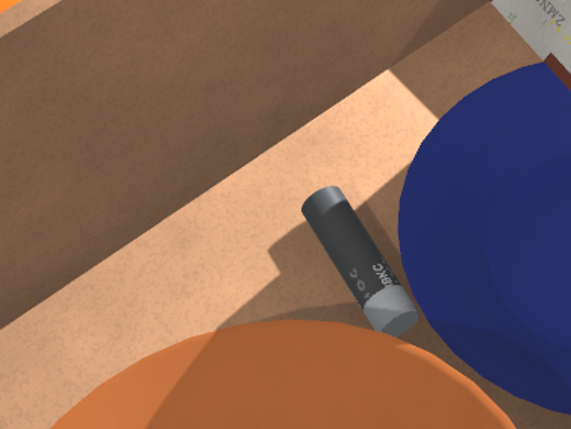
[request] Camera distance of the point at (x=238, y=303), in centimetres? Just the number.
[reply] 75.2
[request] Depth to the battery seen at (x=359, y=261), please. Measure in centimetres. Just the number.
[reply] 74
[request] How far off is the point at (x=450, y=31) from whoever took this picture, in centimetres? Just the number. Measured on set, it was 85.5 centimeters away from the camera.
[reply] 85.5
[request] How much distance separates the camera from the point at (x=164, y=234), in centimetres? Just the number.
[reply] 80.5
